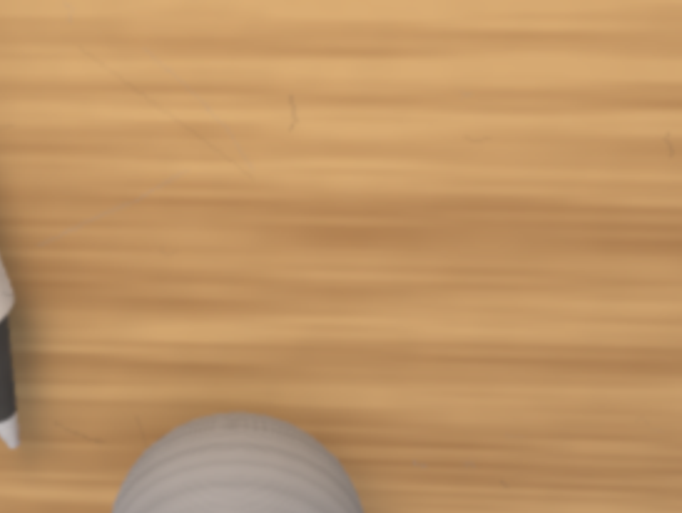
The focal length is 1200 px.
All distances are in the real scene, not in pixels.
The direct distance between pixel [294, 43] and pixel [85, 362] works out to 2.6 inches.
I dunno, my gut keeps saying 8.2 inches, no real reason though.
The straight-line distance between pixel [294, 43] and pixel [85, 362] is 2.6 inches.
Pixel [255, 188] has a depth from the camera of 7.4 inches.
